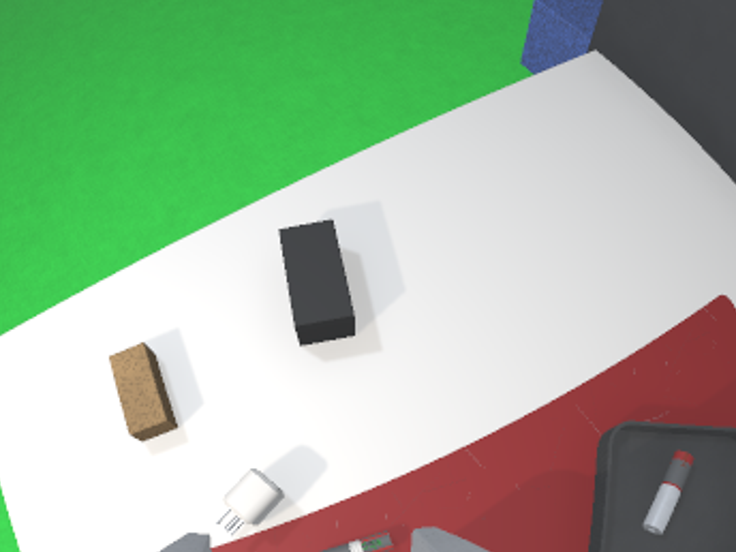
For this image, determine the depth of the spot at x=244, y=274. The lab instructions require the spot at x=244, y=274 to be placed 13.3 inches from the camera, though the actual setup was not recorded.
17.7 inches
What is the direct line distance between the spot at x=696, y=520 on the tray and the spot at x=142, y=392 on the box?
18 inches
